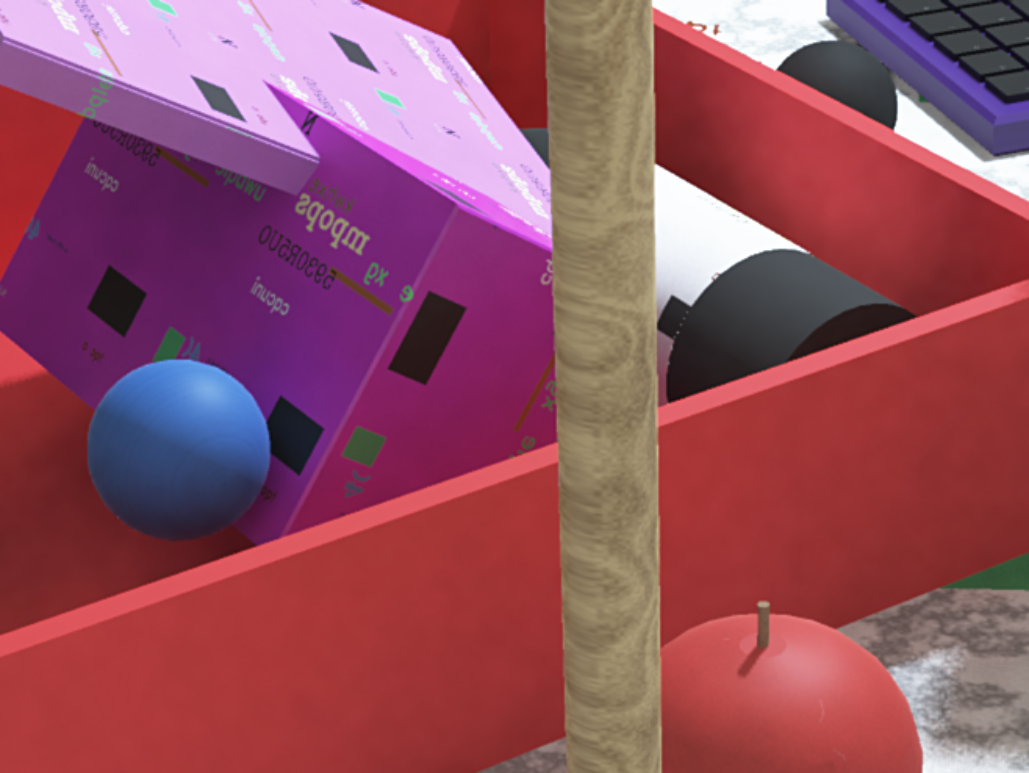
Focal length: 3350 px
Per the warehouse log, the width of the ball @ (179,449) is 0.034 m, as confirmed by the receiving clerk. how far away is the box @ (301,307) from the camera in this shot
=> approx. 0.659 m
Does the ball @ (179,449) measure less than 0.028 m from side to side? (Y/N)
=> N
